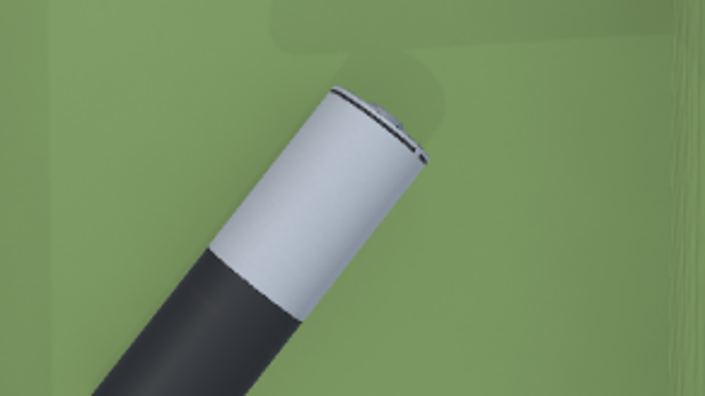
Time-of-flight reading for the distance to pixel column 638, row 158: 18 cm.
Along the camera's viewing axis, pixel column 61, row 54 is 16 cm out.
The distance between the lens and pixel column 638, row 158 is 18 cm.
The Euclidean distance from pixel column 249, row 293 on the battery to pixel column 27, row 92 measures 4 cm.
